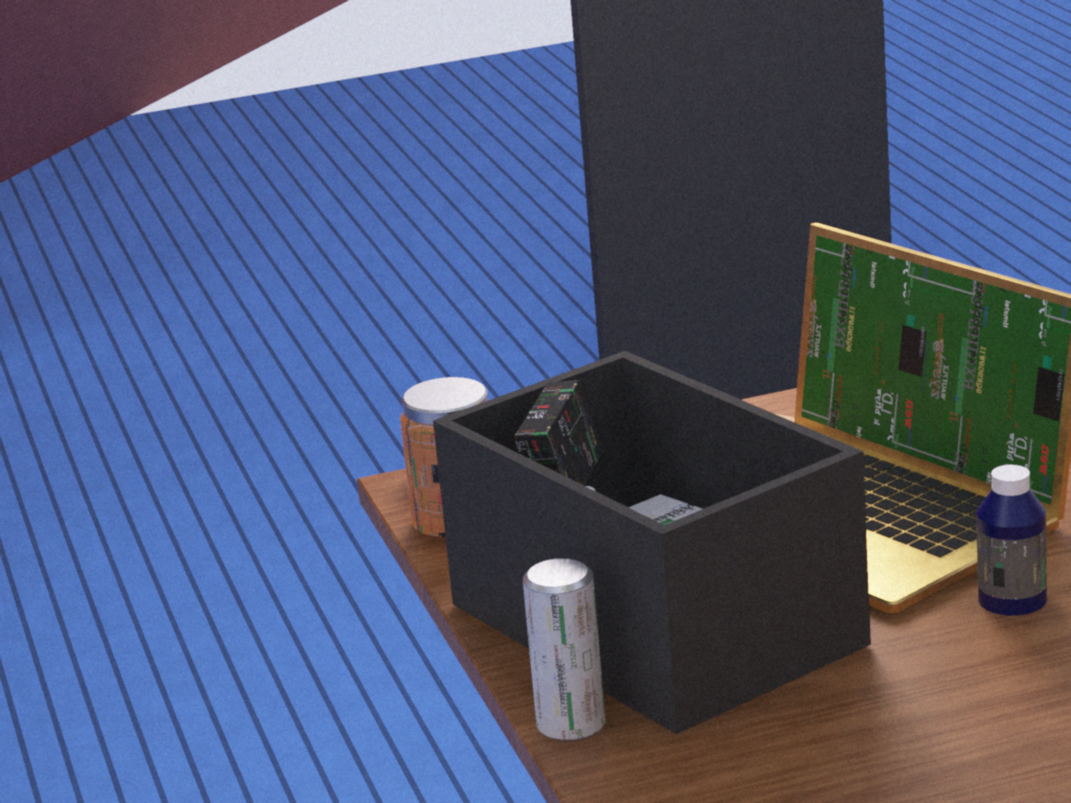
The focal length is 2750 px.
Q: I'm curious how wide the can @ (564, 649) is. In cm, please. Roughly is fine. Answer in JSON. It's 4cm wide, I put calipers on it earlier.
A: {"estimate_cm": 4}
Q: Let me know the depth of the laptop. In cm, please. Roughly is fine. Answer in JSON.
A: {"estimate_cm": 190}
